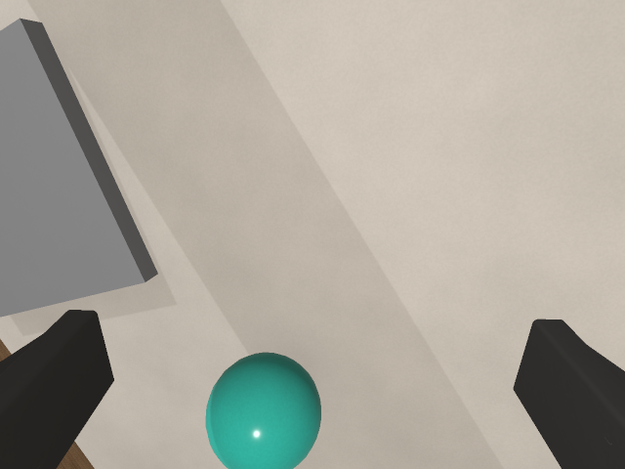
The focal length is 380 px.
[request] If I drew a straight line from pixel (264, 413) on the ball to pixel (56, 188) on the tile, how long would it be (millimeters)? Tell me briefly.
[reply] About 118 mm apart.
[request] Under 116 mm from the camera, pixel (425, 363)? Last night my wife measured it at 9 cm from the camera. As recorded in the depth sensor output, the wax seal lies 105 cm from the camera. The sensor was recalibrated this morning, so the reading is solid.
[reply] yes
